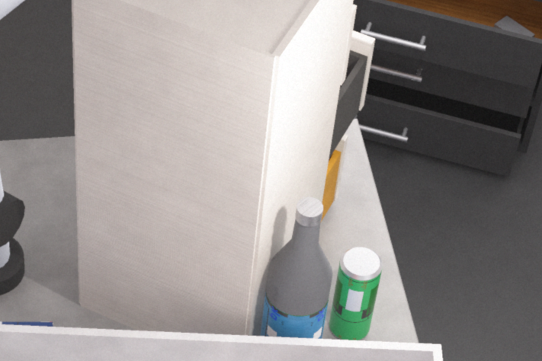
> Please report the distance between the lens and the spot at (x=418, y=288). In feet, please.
I'd estimate 10ft.
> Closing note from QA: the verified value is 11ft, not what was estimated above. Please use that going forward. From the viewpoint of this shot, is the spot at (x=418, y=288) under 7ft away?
No.
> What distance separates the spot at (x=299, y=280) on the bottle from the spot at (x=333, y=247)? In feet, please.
I get 1ft.
